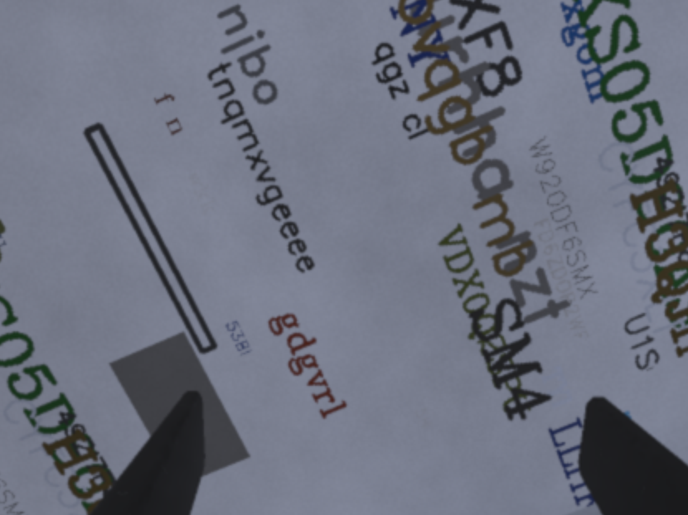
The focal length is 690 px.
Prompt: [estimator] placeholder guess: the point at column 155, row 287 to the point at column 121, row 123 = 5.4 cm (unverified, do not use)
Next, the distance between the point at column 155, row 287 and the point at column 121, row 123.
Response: Roughly 4.2 cm

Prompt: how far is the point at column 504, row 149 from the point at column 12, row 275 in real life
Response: Roughly 12.9 cm

